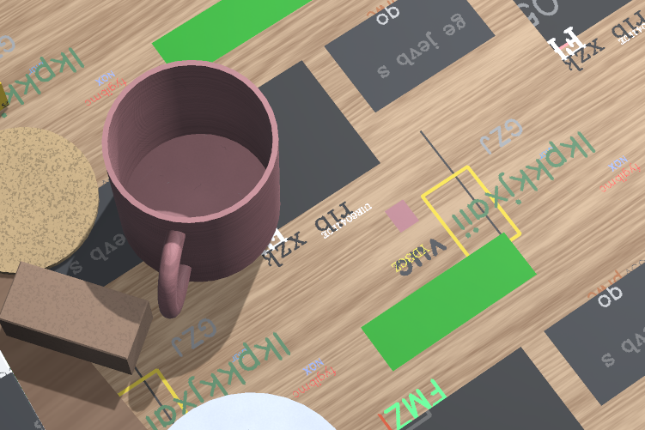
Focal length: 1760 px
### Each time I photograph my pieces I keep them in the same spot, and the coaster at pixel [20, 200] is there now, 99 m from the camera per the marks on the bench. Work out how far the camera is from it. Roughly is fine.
About 99 cm, going by the photo. Is 99 m a typo?

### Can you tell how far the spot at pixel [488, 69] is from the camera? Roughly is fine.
103 cm

